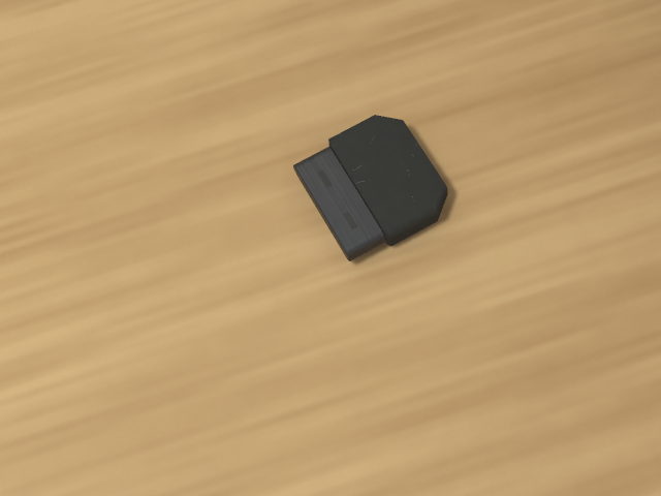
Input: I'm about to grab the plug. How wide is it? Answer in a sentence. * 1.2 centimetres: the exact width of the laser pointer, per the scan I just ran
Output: I'd estimate 3.3 centimetres.
